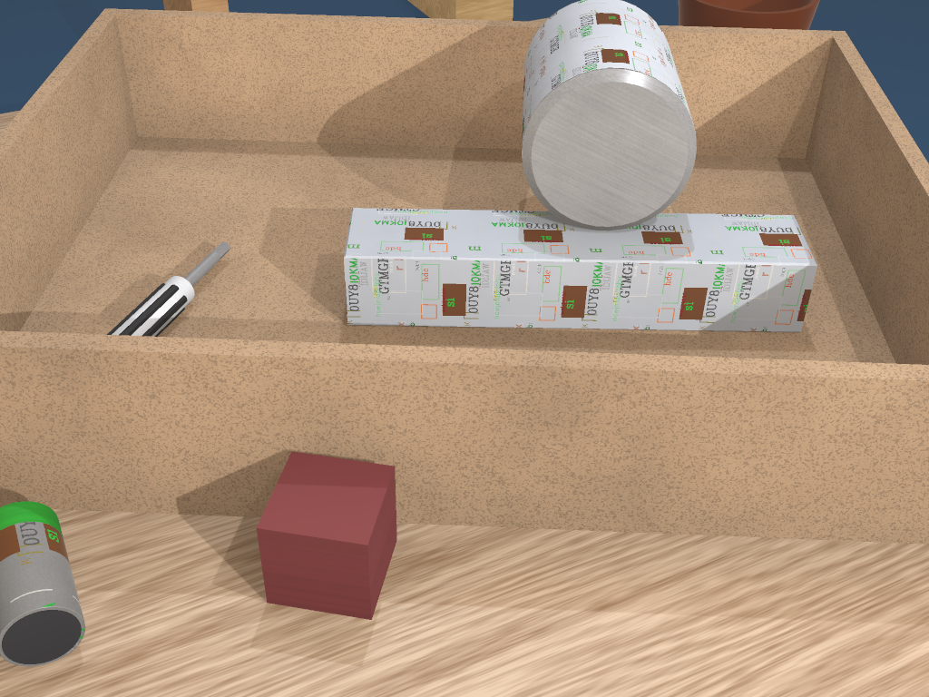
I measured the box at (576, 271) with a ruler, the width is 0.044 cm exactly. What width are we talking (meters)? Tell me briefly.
Roughly 0.044 metres. The 0.044 cm figure must have the wrong number or unit.

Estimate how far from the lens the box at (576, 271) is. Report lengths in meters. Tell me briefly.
I'd estimate 0.471 metres.

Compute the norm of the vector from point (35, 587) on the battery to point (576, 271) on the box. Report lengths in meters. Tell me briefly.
0.248 metres or so.

